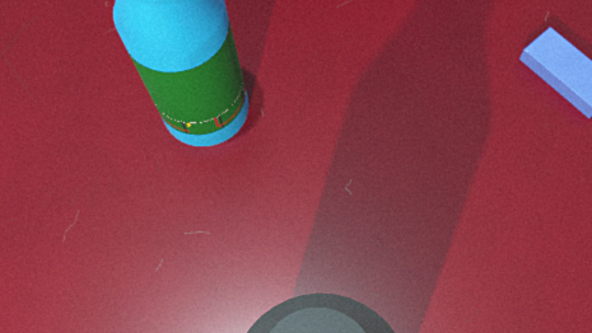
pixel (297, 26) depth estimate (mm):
416
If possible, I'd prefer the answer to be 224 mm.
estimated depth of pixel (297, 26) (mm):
416
